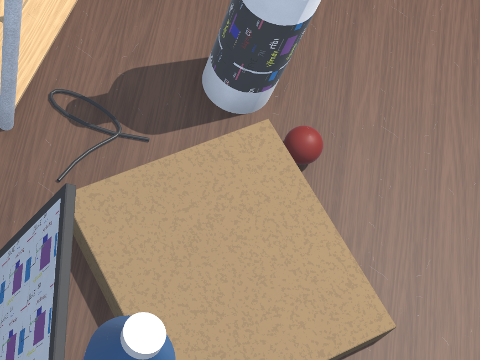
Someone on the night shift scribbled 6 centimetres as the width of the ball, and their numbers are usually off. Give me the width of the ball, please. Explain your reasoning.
Distance from the camera ≈ 90.5 cm
Edges: (289, 153), (320, 134)
Size in the image = √((320 − 289)² + (153 − 134)²) = 36 px
Focal length ≈ 900 px
Real size = distance from the camera × size in the image / focal length = 90.5 × 36 / 900 = 3.6 cm
